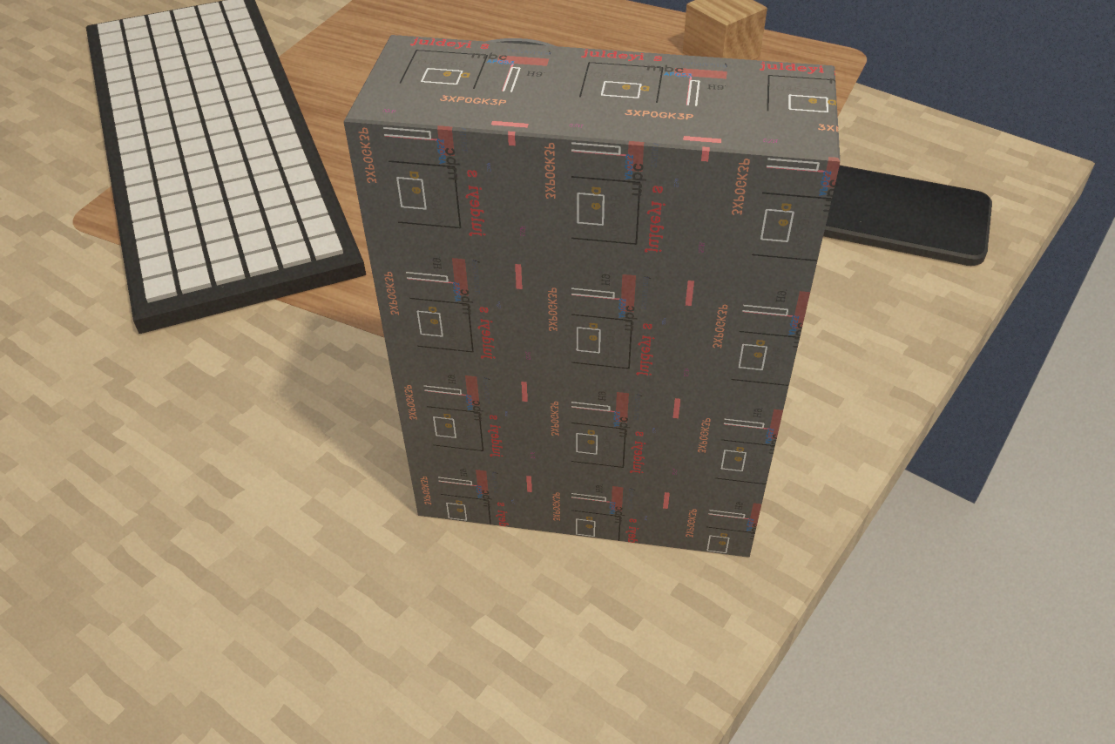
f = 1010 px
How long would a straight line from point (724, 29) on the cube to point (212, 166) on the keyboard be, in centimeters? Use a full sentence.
Point (724, 29) on the cube and point (212, 166) on the keyboard are 36.7 centimeters apart.
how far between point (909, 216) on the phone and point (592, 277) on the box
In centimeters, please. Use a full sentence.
A straight line from point (909, 216) on the phone to point (592, 277) on the box would be 33.9 centimeters long.
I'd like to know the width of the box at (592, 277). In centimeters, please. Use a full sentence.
The true width of the box at (592, 277) is 15.5 centimeters.
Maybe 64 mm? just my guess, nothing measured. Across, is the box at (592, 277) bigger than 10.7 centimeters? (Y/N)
Y.
